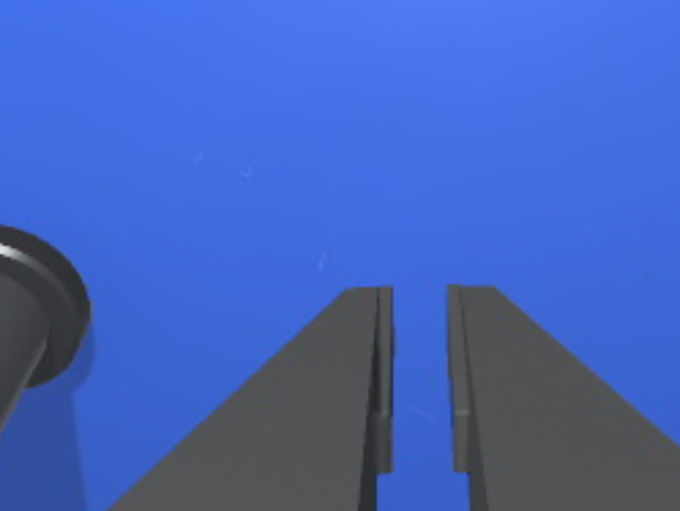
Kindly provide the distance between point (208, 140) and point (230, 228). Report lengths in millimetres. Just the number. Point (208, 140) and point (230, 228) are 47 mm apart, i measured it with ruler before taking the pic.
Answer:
47
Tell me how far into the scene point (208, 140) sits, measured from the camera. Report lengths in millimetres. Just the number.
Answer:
479
